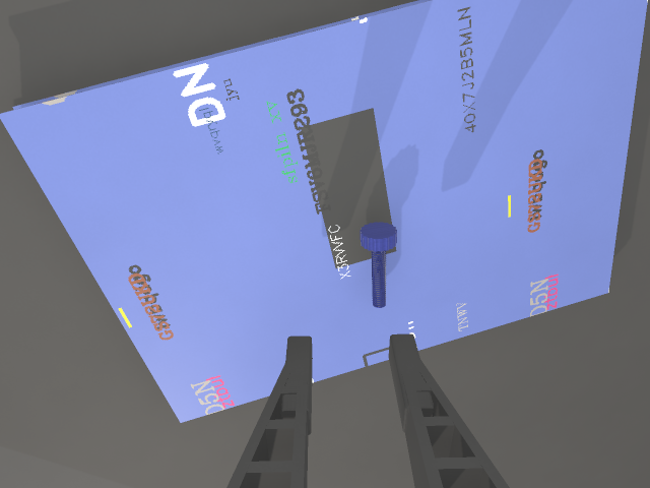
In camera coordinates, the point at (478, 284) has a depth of 0.207 m.
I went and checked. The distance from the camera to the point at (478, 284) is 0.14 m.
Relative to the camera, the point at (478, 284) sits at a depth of 0.14 m.
